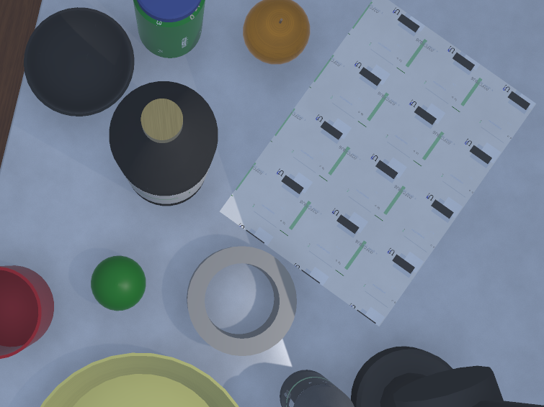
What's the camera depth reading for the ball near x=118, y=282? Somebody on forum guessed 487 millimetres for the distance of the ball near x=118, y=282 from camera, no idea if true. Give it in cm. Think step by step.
True size ≈ 5.6 cm
Edge pixels: (91, 283), (145, 283)
Size in pixels = 145 - 91 = 54 px
Focal length ≈ 840 px
Depth = focal length * true size / size in pixels = 840 * 5.6 / 54 = 87.1 cm
